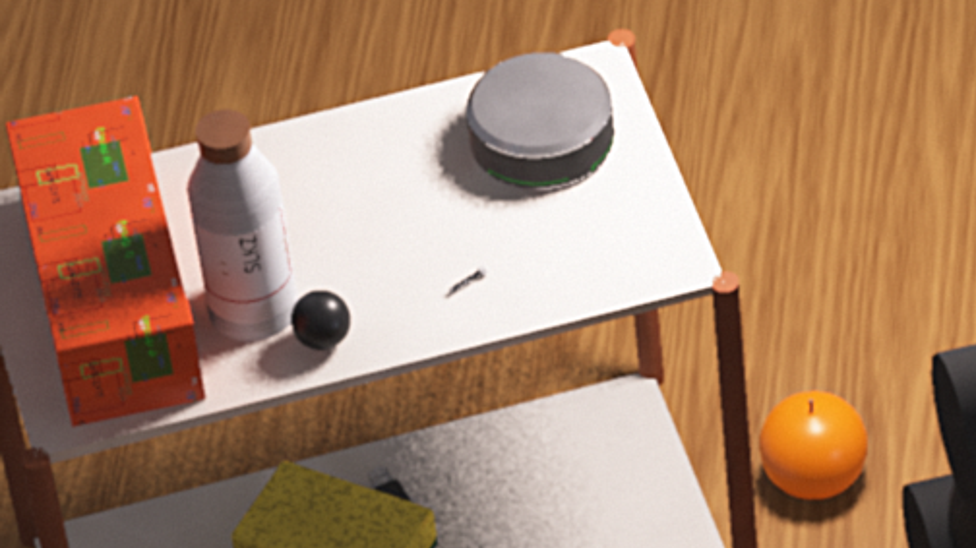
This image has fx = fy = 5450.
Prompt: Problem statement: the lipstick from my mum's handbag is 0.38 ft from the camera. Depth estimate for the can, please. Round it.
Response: 10 ft

